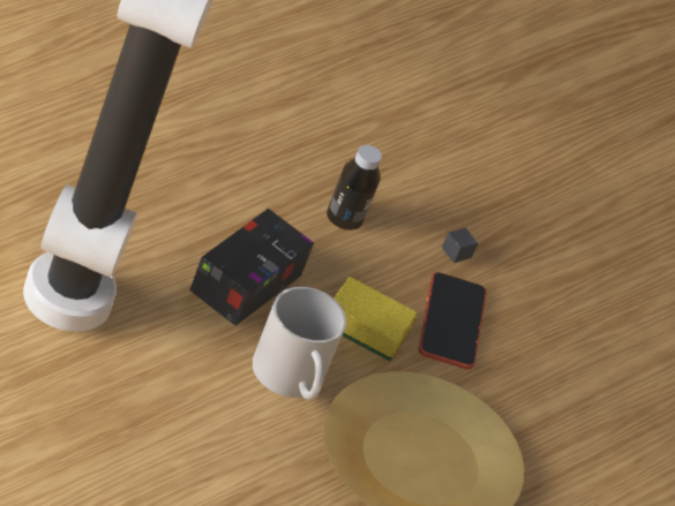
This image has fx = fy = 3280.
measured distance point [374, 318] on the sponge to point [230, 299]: 0.18 m
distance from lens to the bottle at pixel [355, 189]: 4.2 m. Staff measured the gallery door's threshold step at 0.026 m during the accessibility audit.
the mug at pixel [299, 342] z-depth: 3.95 m
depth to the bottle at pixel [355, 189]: 4.2 m
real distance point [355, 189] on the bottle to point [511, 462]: 0.43 m
